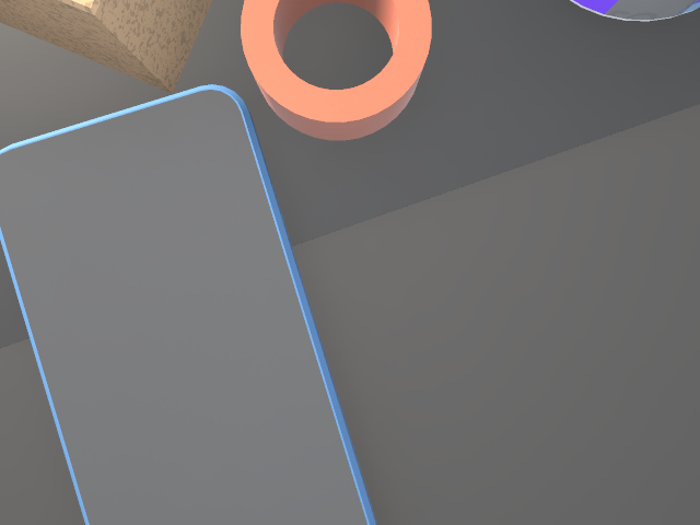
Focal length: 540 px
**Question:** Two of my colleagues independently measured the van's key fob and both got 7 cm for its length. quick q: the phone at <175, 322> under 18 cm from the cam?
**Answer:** Yes.

